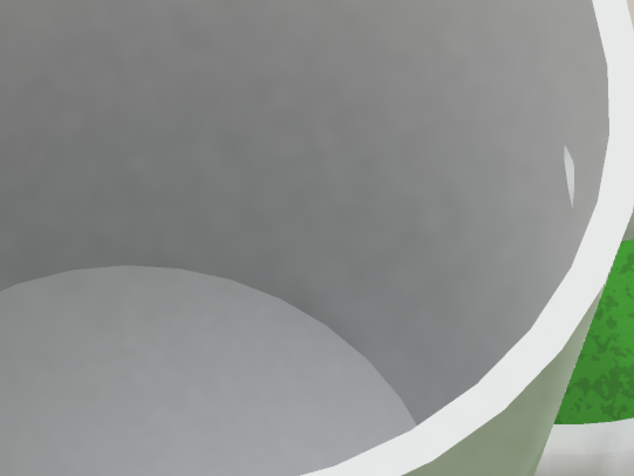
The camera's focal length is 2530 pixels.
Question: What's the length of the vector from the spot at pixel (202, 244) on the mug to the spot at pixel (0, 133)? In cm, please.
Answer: 3.8 centimetres

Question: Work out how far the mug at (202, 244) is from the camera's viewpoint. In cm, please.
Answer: 31.5 centimetres

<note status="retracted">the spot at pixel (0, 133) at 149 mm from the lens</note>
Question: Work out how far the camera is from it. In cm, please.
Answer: 28.6 centimetres

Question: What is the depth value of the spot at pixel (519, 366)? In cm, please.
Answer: 19.9 centimetres

